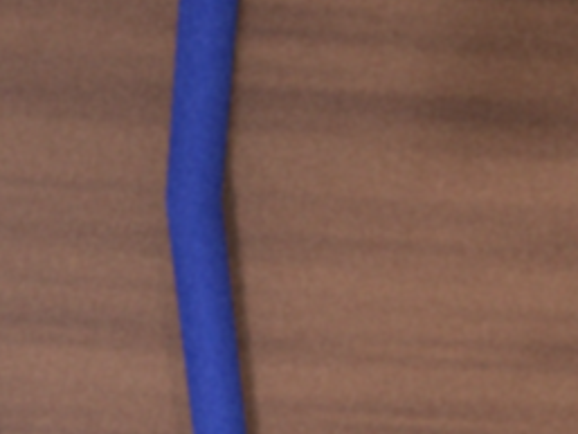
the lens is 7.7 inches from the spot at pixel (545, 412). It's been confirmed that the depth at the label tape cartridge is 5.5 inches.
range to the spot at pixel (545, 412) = 7.7 inches
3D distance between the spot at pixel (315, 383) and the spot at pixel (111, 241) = 1.4 inches
